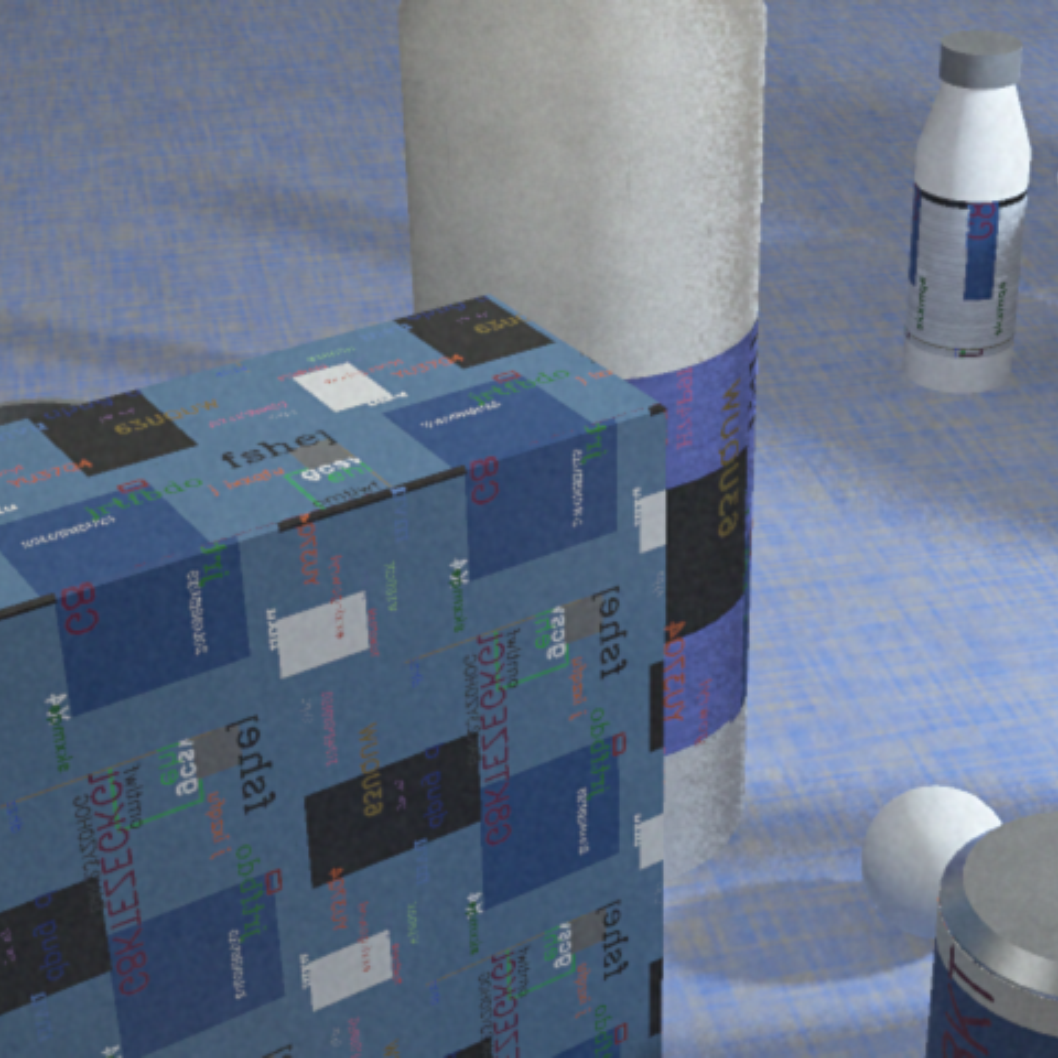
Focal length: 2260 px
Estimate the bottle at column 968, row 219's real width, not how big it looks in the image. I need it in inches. 1.6 in.
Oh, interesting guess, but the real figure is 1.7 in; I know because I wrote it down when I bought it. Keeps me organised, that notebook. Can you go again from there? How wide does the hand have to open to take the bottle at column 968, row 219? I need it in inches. 1.7 in.
